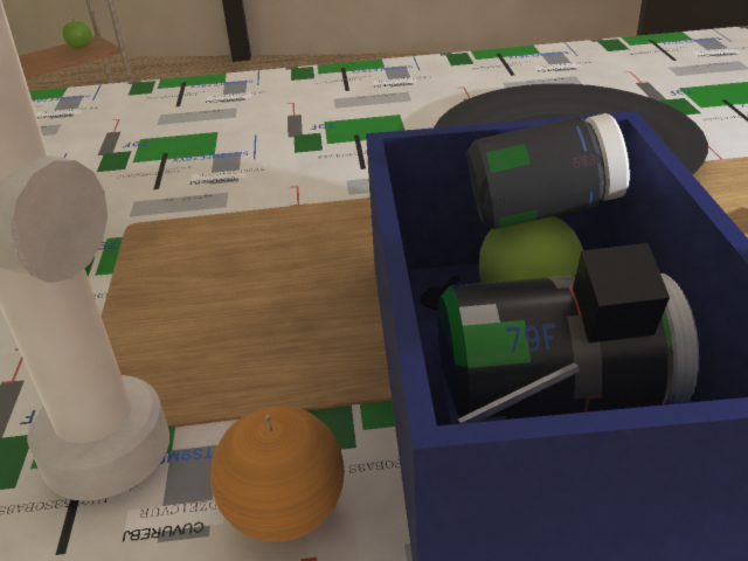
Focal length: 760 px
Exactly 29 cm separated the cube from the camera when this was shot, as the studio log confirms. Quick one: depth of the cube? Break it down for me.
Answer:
Distance from the camera = 29.0 cm (from the question)
There's nothing to calculate: the depth is 29.0 cm.
